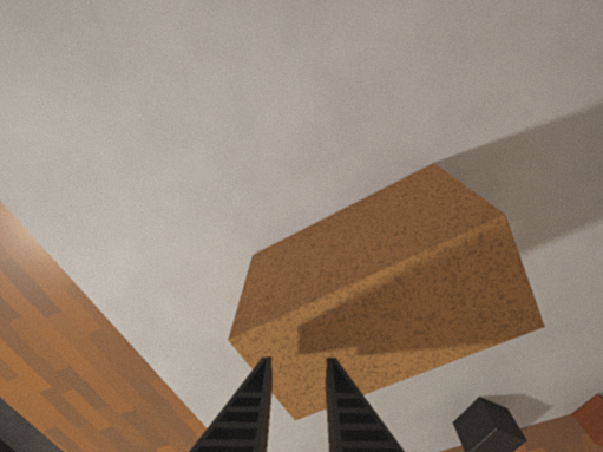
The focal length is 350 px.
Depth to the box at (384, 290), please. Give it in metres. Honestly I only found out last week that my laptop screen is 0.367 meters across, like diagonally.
0.134
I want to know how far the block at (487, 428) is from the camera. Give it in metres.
0.245
